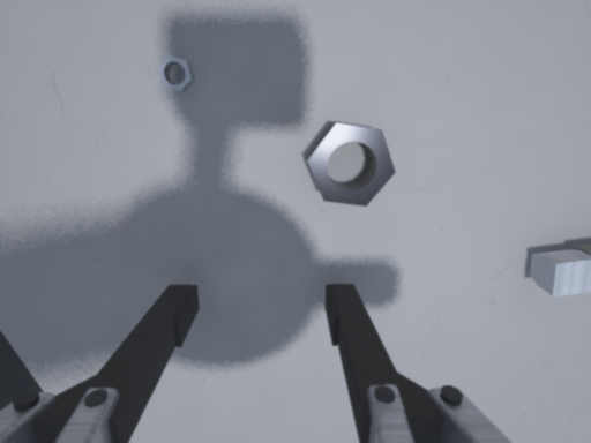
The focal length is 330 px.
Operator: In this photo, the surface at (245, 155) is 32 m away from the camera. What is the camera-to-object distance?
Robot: About 0.121 m, going by the photo. Is 32 m a typo?
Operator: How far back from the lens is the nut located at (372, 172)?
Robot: 0.114 m.
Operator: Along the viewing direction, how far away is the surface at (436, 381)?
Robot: 0.156 m.
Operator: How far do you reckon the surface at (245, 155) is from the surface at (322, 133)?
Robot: 0.029 m.
